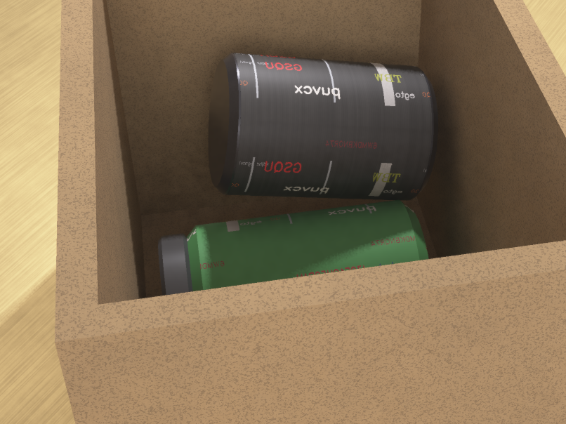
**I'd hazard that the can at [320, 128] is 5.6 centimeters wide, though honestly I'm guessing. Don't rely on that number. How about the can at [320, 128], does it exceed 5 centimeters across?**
yes

